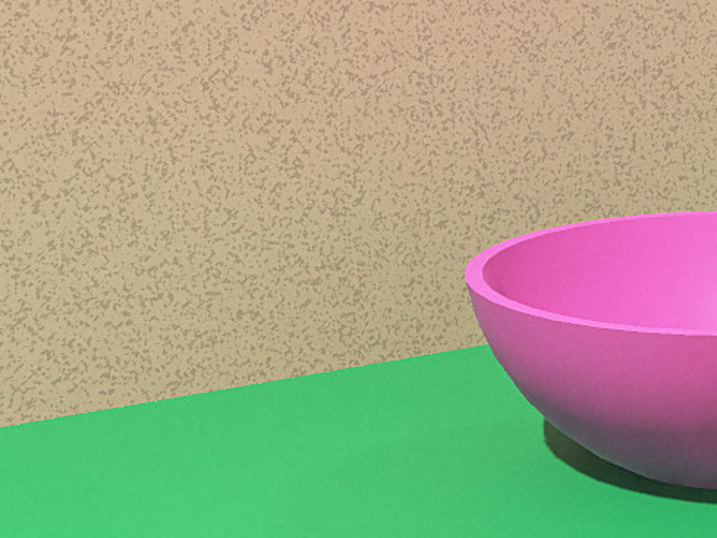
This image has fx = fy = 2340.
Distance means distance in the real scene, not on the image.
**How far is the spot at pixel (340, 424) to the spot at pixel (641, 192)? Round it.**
Roughly 10 cm.

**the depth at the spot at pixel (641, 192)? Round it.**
49 cm or so.

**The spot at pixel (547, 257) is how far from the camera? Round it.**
I'd say 43 cm.

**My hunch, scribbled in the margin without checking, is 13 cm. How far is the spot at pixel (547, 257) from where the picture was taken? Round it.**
The depth is 43 cm.

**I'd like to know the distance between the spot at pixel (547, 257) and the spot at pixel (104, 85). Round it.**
Just about 9 cm.

